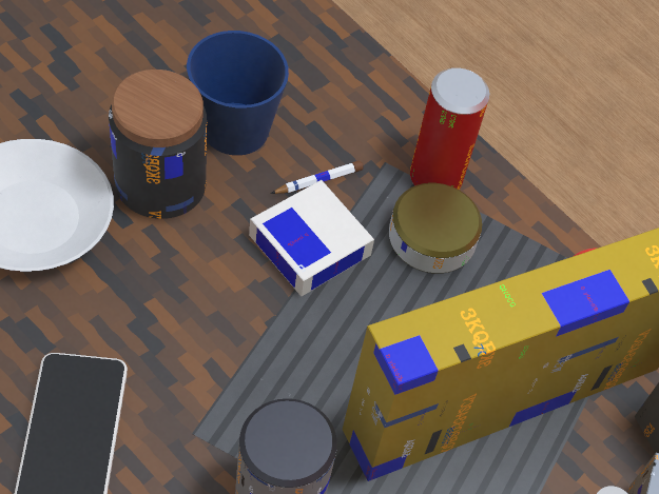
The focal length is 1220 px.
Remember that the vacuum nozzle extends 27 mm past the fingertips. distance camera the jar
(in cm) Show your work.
Real span ~ 8.0 cm
Endpoints: (111, 144), (206, 144)
Span in the image = 206 - 111 = 95 px
Depth = focal length * real span / span in the image = 1220 * 8.0 / 95 = 102.7 cm
